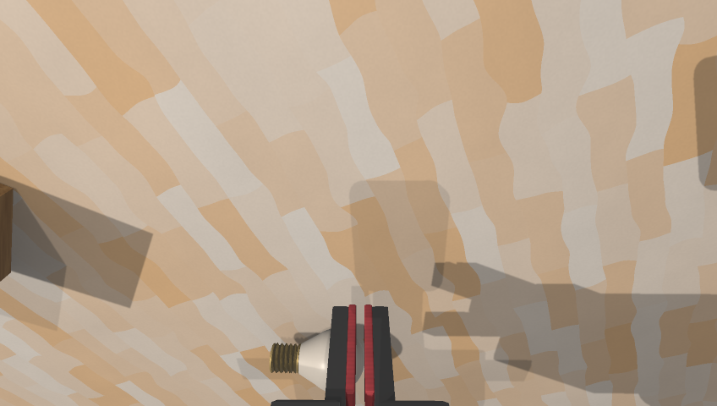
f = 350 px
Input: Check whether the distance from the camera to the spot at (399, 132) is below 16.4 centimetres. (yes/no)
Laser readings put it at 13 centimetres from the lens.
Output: yes
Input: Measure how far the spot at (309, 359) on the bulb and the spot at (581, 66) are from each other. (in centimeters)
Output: 16.5 centimetres
